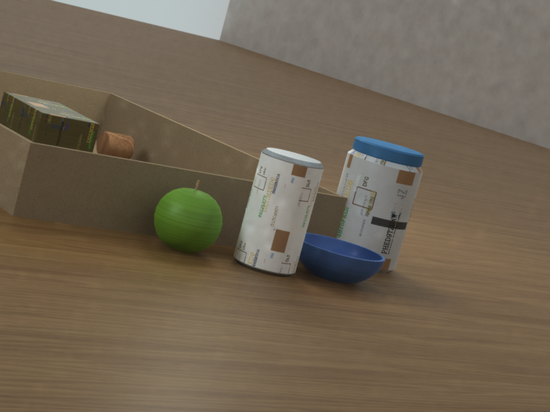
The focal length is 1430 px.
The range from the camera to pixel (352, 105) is 467.5cm.
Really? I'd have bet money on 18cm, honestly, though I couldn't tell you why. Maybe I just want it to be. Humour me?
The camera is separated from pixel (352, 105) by 467.5cm.
